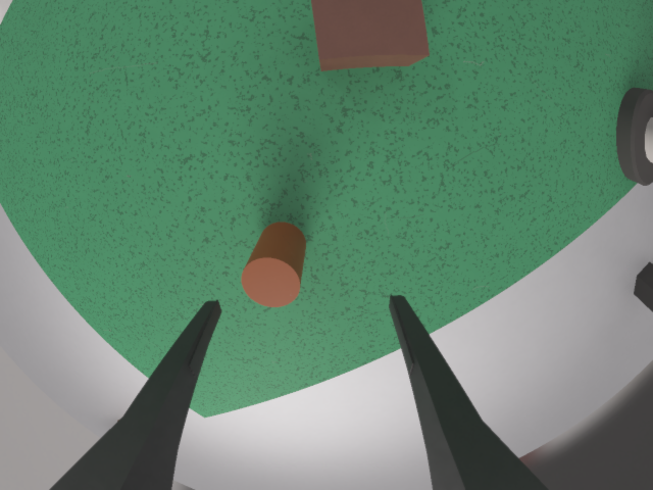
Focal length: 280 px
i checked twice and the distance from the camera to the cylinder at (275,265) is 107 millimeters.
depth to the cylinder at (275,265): 107 millimeters
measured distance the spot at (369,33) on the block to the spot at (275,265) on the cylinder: 93 millimeters
